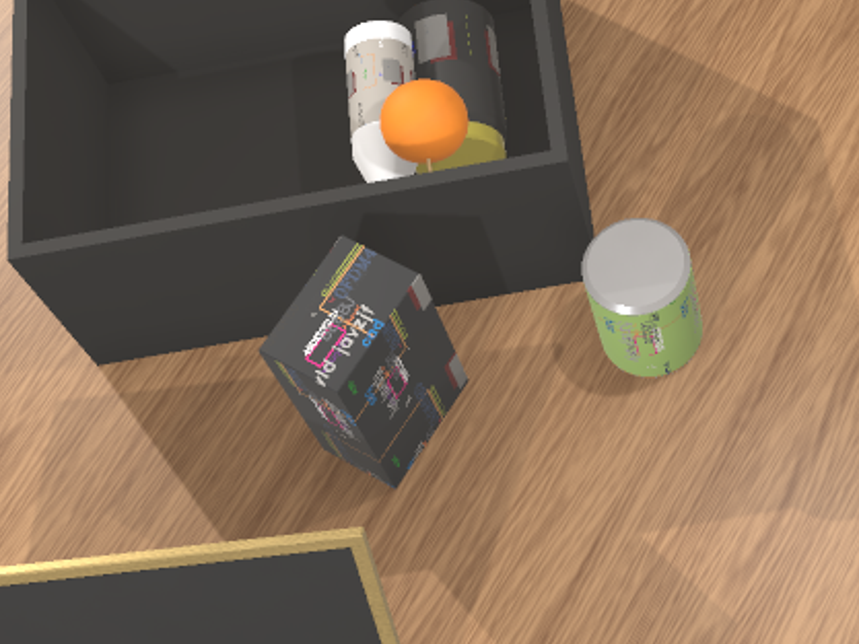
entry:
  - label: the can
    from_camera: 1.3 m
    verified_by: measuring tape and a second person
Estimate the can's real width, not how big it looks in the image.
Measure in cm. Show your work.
Distance from the camera = 130.0 cm (from the question)
Edge pixels: (593, 308), (696, 287)
Size in pixels = sqrt((696 - 593)**2 + (308 - 287)**2) = 105 px
Focal length ~ 1930 px
Physical size = distance from the camera * size in pixels / focal length = 130.0 * 105 / 1930 = 7.1 cm
